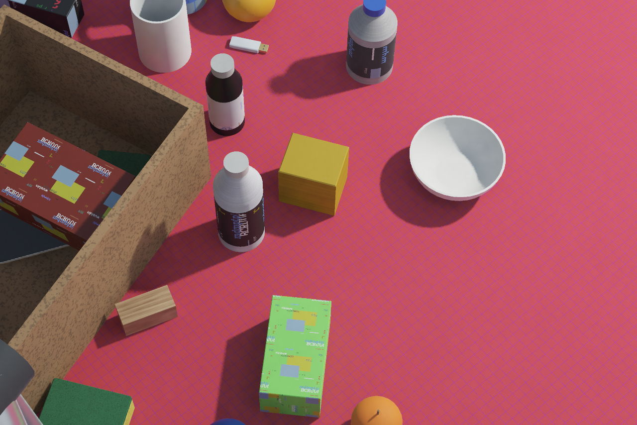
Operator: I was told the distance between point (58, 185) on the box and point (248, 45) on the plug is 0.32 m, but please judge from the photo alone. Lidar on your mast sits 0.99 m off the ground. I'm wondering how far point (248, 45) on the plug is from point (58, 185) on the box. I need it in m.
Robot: ~0.38 m
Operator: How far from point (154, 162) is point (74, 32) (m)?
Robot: ~0.39 m
